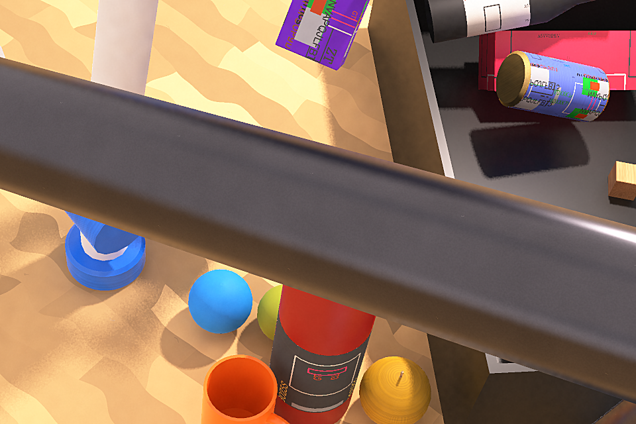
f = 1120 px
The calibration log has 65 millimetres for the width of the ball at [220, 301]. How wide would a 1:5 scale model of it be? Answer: That would be 13 millimetres.
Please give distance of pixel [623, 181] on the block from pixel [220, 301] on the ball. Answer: Between pixel [623, 181] on the block and pixel [220, 301] on the ball, the distance is 516 millimetres.
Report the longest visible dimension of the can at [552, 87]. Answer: The true length of the can at [552, 87], not its pixel size, is 135 millimetres.
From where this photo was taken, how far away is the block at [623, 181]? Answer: The range from the camera to the block at [623, 181] is 1326 millimetres.
